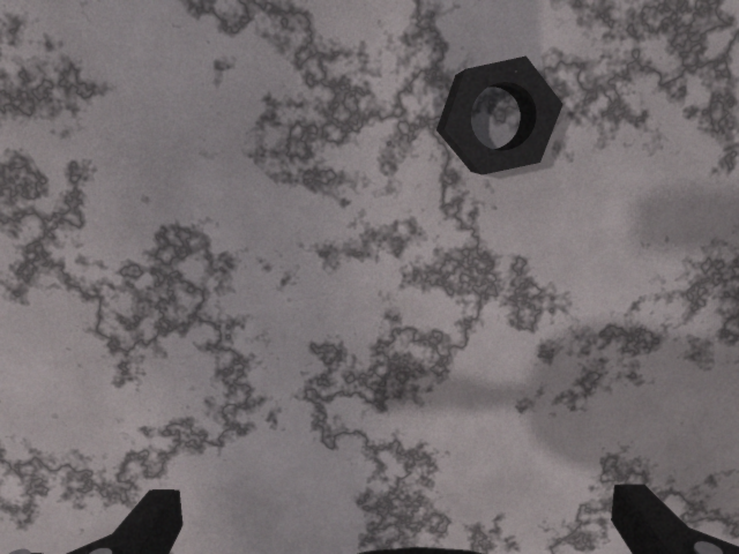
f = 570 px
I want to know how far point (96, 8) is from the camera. 21.5cm
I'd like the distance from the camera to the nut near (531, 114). 21.6cm
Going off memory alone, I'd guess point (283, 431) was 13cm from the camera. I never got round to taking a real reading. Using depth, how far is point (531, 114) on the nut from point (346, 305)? 10.6cm
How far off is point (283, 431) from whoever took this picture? 25.9cm
